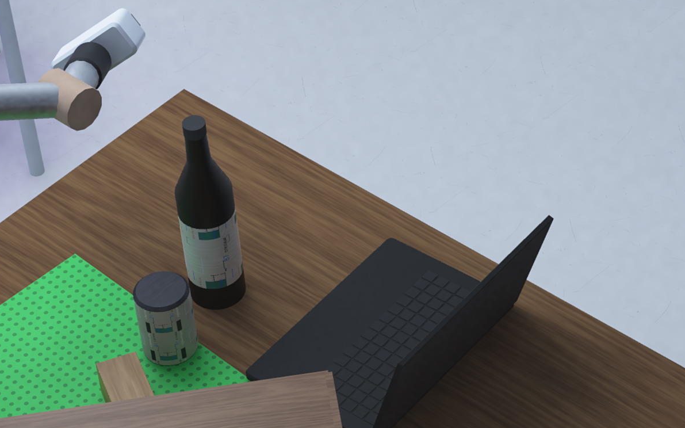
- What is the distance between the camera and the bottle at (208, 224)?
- around 2.99 metres
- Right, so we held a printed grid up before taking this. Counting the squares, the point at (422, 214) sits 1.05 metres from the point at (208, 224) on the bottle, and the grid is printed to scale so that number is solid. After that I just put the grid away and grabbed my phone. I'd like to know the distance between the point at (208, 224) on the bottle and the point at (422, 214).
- 1.05 metres
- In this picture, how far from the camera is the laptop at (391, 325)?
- around 2.77 metres
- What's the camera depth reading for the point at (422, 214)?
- around 3.74 metres
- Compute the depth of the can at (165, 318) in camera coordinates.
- around 2.7 metres
